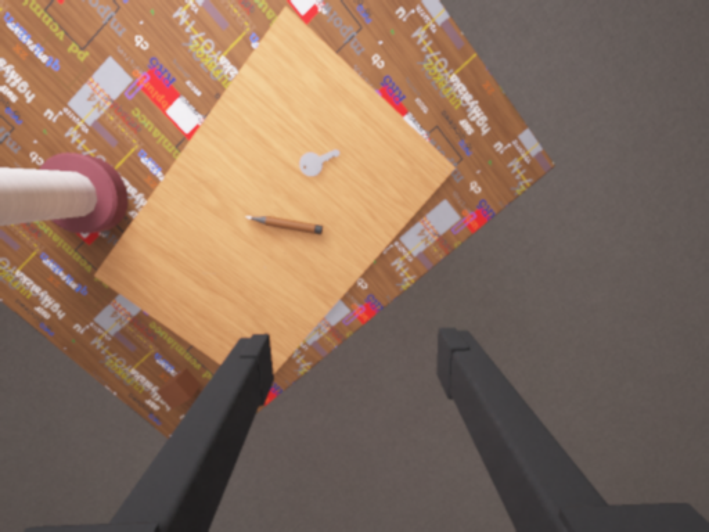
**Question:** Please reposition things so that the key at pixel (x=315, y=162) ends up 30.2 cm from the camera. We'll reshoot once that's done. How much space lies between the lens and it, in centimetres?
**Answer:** Relative to the camera, the key at pixel (x=315, y=162) sits at a depth of 38.6 cm.

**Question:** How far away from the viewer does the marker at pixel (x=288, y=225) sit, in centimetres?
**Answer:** The camera sees the marker at pixel (x=288, y=225) at a depth of 39.3 cm.

